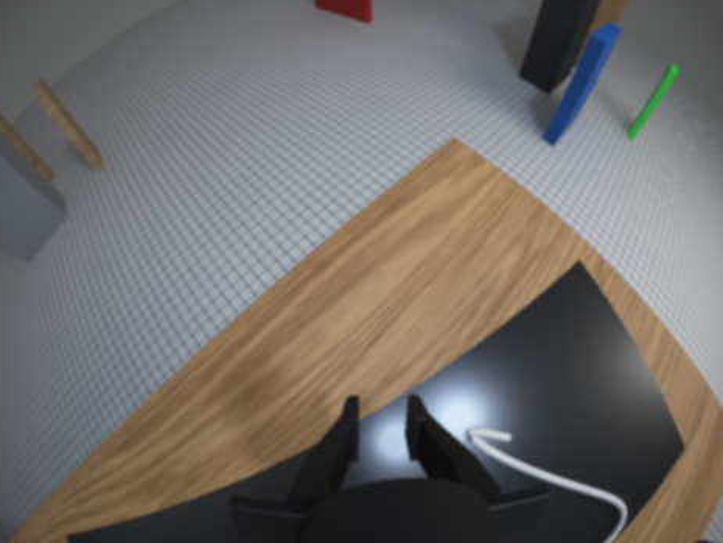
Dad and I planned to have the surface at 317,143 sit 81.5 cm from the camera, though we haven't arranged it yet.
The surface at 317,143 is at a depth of 122.4 cm.
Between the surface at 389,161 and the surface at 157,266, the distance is 95.2 cm.
